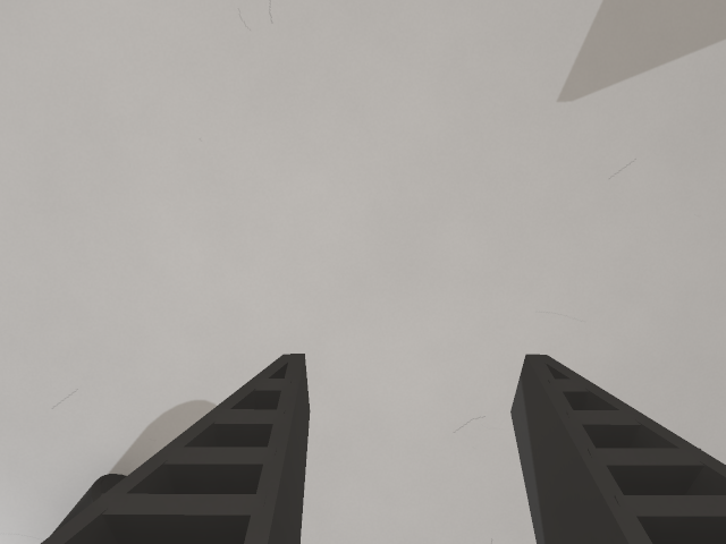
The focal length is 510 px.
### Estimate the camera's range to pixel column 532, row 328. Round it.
16 cm

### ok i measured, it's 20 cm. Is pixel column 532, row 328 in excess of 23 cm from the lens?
no

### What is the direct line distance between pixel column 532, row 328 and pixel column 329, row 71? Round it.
12 cm

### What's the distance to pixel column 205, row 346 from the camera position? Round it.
19 cm

